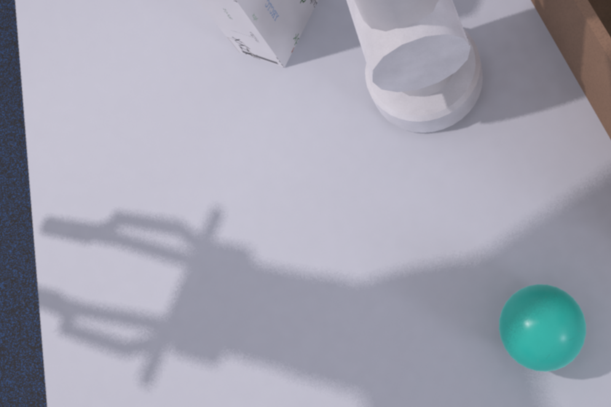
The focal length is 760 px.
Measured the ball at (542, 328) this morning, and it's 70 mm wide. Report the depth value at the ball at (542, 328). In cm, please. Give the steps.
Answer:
Actual span = 7.0 cm (as stated)
Edges: (499, 327), (585, 327)
Span in the image = 585 − 499 = 86 px
Distance from the camera = focal length × actual span ÷ span in the image = 760 × 7.0 ÷ 86 = 61.9 cm
